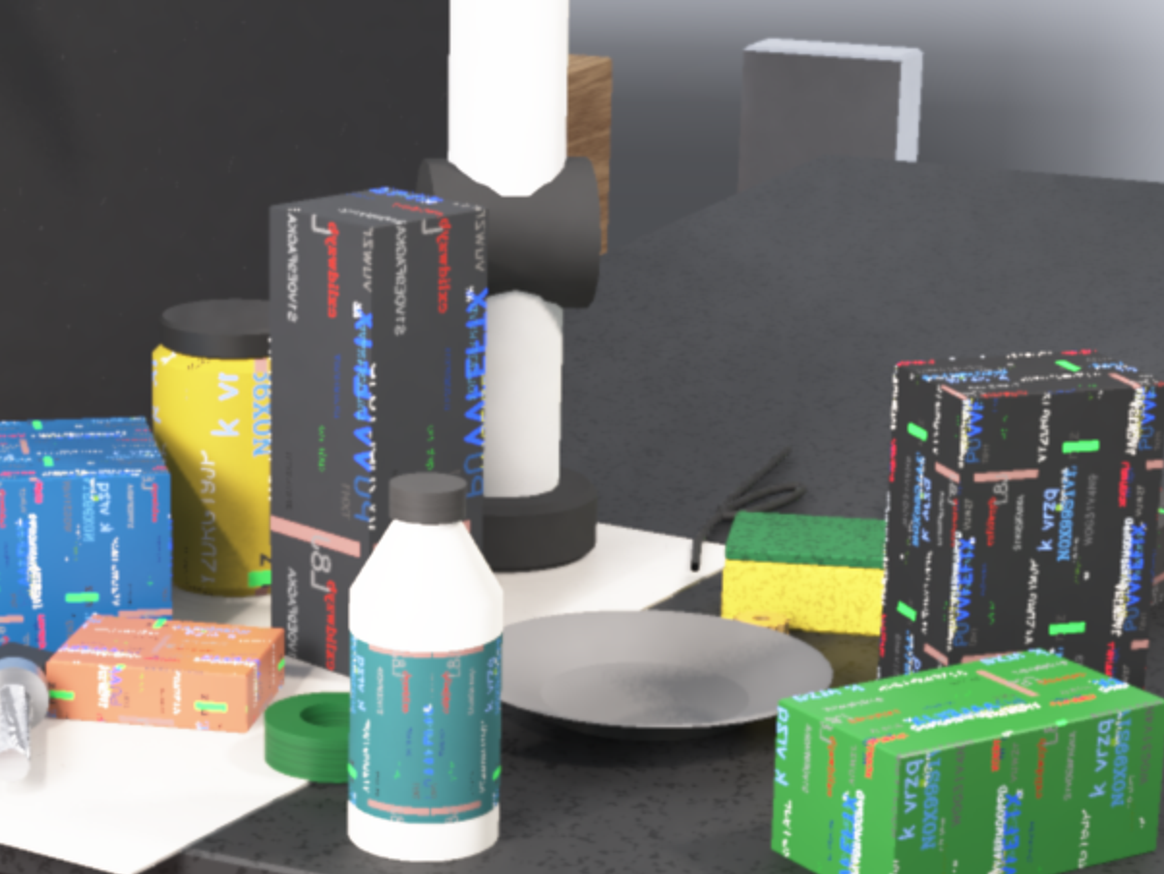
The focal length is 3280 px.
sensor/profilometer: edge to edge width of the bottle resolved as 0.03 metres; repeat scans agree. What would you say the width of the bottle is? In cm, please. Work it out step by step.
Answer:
Actual span ≈ 3.0 cm, as given
Answer: 3.0 cm
